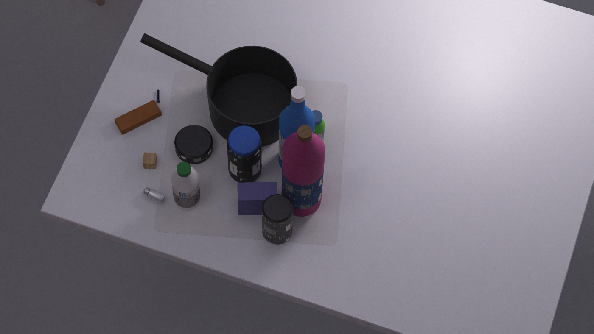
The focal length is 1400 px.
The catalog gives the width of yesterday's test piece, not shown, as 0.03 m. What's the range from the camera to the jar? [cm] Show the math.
Actual size ≈ 7.3 cm
Edges: (227, 154), (261, 153)
Apparent size = √((261 − 227)² + (154 − 153)²) = 34 px
Distance = focal length × actual size ÷ apparent size = 1400 × 7.3 ÷ 34 = 300.6 cm
